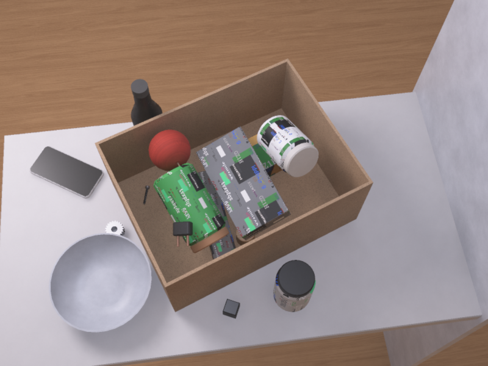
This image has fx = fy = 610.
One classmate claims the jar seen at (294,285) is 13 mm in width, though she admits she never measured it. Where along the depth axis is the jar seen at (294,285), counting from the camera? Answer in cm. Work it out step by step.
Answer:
Actual span ≈ 6.7 cm
Edge pixels: (275, 281), (313, 290)
Apparent span = √((313 − 275)² + (290 − 281)²) = 39 px
Distance from the camera = focal length × actual span / apparent span = 610 × 6.7 / 39 = 104.8 cm
